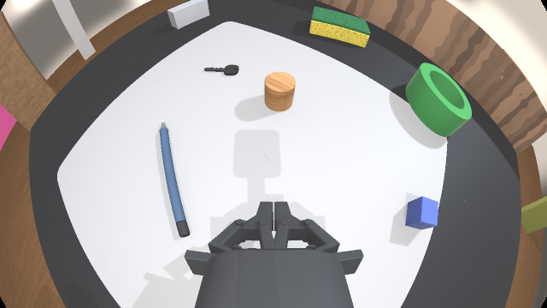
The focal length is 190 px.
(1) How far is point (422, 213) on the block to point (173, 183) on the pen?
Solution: 23.2 cm.
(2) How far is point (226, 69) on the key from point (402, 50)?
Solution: 36.5 cm.
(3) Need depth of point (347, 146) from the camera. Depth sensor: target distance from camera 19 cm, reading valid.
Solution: 19 cm.
